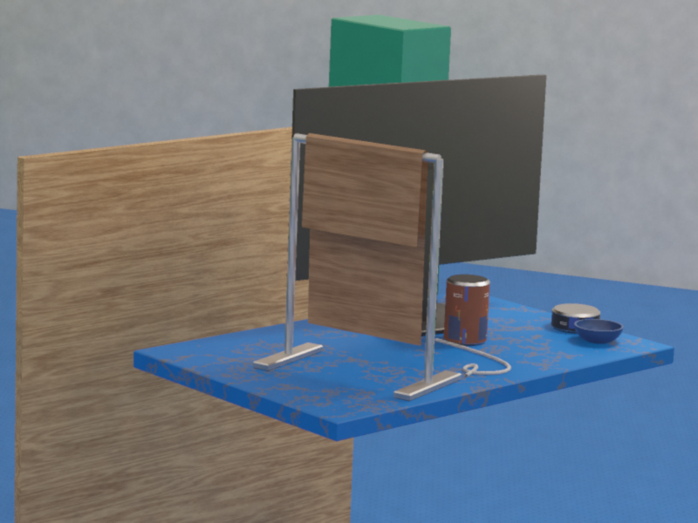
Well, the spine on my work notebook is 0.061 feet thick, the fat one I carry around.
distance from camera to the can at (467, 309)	12.9 feet
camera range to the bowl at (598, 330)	13 feet
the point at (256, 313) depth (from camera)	14.5 feet
